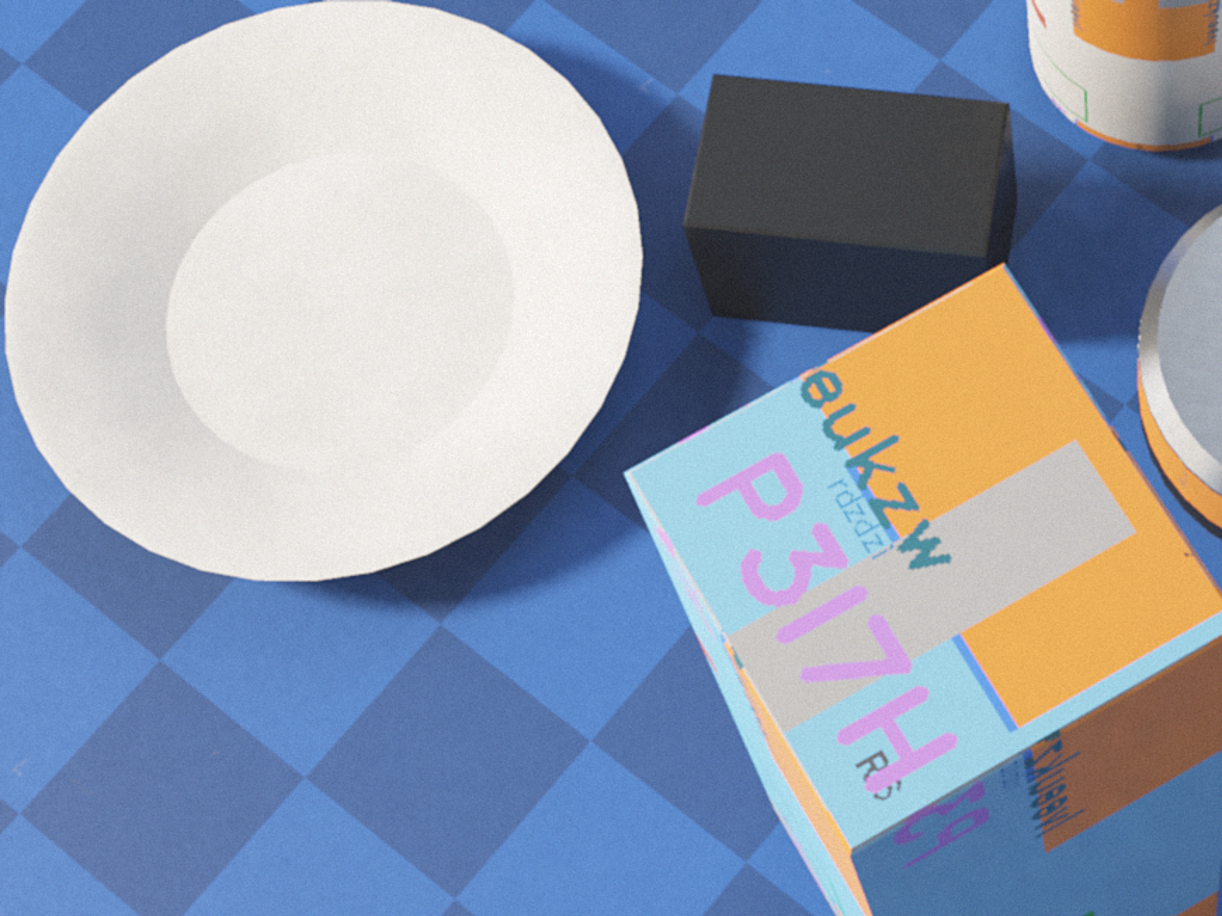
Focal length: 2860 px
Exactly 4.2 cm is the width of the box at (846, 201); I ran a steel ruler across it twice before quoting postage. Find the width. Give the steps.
Real size: about 4.2 cm (given)
Answer: 4.2 cm
